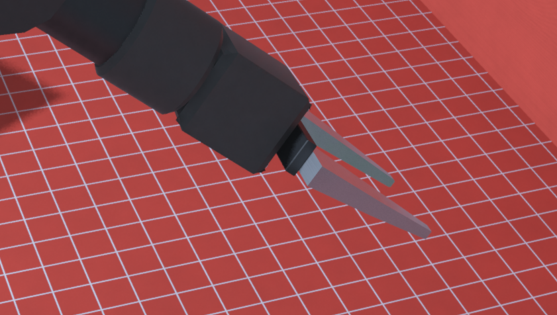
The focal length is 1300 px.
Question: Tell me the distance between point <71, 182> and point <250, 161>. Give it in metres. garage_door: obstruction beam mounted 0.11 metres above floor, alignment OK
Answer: 0.386 metres

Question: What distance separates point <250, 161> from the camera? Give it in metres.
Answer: 0.632 metres

